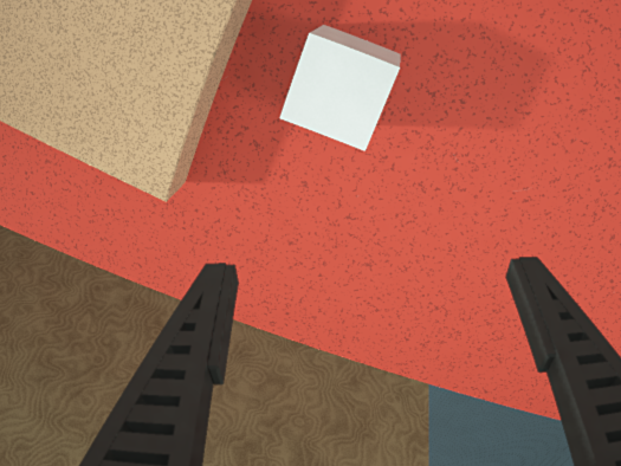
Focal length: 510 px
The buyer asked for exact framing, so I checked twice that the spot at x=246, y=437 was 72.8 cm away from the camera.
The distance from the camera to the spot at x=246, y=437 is 72.8 cm.
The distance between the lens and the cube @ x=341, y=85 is 25.2 cm.
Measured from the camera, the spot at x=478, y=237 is 33.1 cm away.
